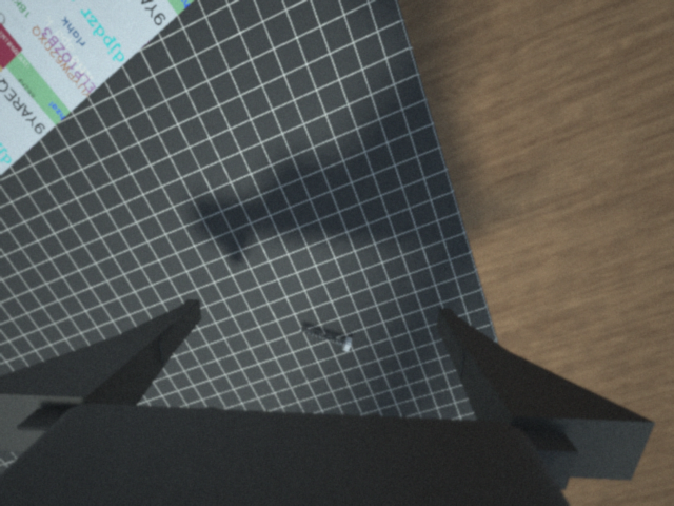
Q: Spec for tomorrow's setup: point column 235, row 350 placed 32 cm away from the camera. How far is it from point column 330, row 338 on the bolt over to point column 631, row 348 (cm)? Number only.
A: 132
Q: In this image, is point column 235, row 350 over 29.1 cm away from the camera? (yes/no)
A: no
